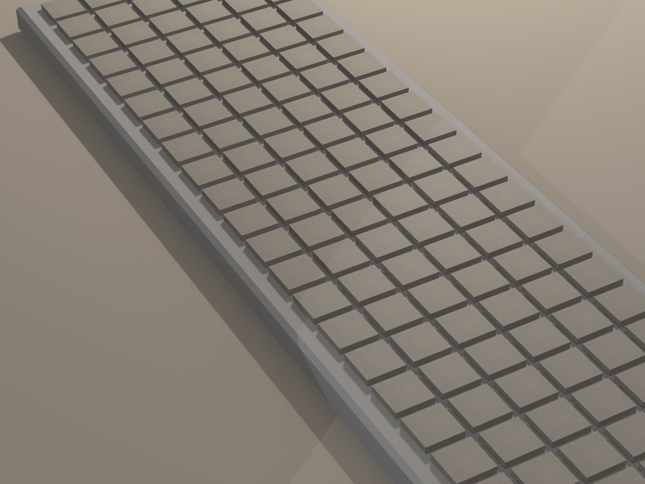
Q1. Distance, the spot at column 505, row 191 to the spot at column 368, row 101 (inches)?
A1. 3.4 inches.

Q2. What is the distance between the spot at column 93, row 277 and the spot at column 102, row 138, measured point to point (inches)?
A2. 3.8 inches.

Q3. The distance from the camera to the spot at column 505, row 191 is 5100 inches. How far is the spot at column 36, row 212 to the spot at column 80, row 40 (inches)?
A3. 4.3 inches.

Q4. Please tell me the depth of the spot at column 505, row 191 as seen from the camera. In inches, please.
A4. I think there's been a mix-up: it looks like 26.4 inches, not 5100 inches.

